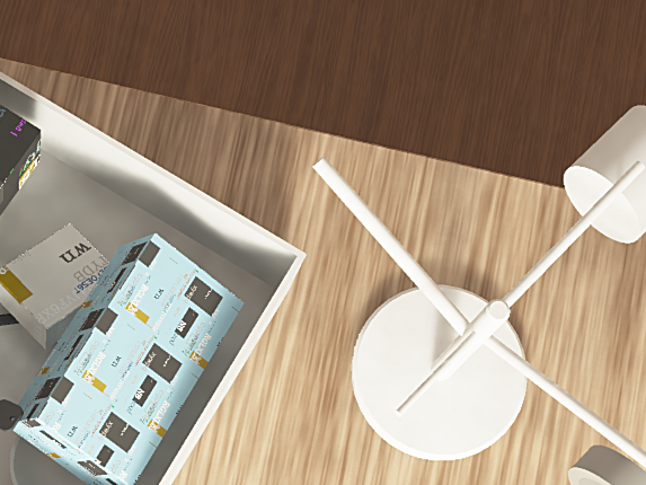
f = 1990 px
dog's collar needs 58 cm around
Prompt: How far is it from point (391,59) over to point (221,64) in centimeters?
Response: Measured point to point, point (391,59) and point (221,64) are 23 cm apart.

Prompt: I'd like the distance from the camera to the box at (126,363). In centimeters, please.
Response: The distance from the camera to the box at (126,363) is 149 cm.

